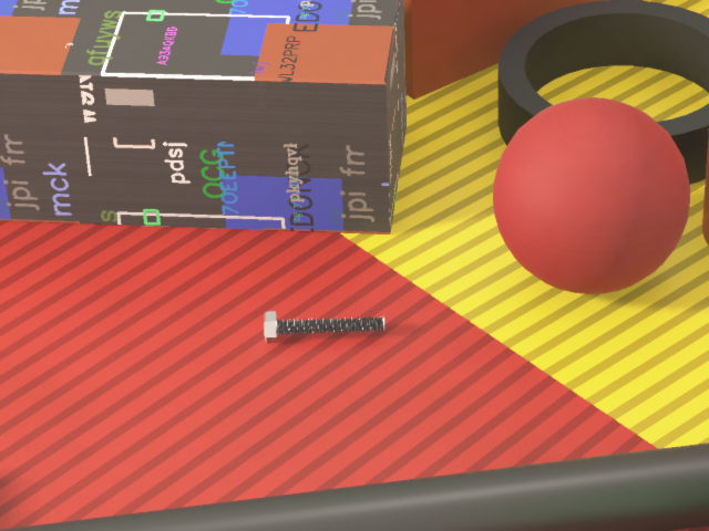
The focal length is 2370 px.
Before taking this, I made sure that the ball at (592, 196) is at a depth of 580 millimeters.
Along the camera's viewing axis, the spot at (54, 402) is 587 millimeters out.
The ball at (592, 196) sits 580 millimeters from the camera.
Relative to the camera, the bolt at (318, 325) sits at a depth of 600 millimeters.
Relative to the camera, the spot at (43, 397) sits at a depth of 588 millimeters.
